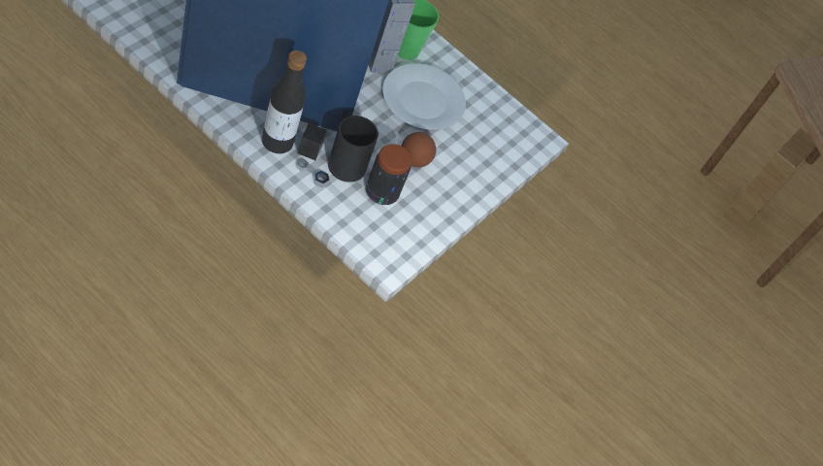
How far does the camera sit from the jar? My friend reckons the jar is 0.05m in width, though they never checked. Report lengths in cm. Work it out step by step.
True span ≈ 6.2 cm
Edges: (372, 168), (405, 180)
Span in the image = √((405 − 372)² + (180 − 168)²) = 35 px
Focal length ≈ 1120 px
Distance from the camera = focal length × true span ÷ span in the image = 1120 × 6.2 ÷ 35 = 198.4 cm
